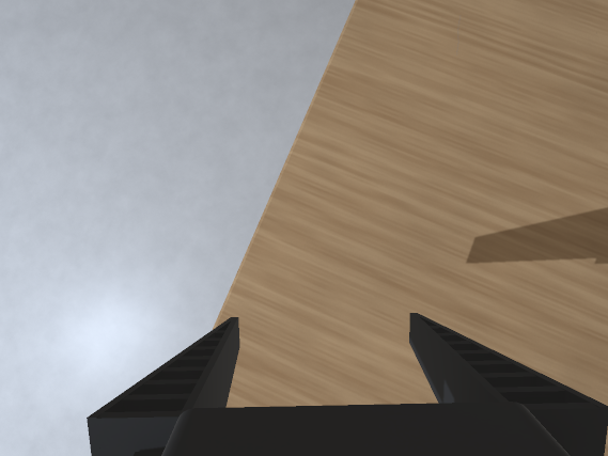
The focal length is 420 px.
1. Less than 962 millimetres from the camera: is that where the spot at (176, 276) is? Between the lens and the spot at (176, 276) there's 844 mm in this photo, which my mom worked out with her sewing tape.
yes
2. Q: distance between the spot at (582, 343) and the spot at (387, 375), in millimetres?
89 millimetres
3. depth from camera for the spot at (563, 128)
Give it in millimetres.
201 millimetres.
